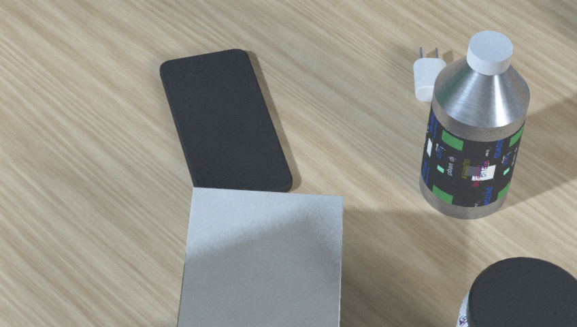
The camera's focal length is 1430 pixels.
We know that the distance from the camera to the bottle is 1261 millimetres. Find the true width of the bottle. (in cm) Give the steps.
Distance = 126.1 cm (your figure)
Endpoints: (429, 115), (521, 134)
Size in pixels = sqrt((521 - 429)^2 + (134 - 115)^2) = 94 px
Actual size = distance * size in pixels / focal length = 126.1 * 94 / 1430 = 8.3 cm
